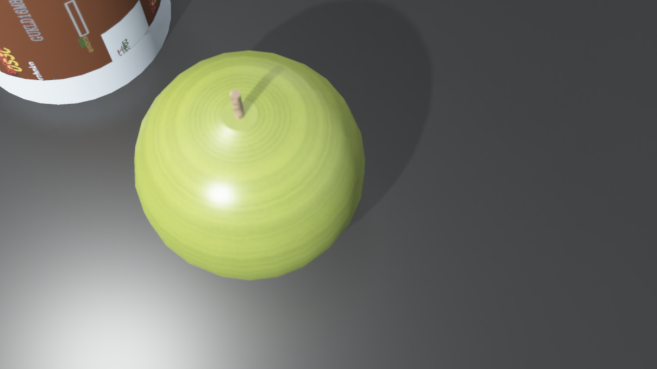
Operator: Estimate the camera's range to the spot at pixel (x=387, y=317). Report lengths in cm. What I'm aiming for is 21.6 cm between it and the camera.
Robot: 25.3 cm
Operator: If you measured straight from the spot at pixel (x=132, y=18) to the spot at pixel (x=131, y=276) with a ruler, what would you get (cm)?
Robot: 7.8 cm
